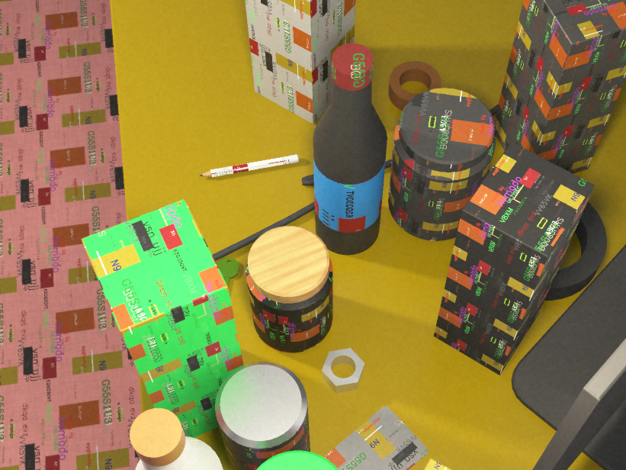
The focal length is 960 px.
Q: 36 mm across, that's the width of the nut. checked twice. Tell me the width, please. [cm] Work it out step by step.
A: Real size = 3.6 cm (from the question)
No estimate is needed, so the answer is 3.6 cm.
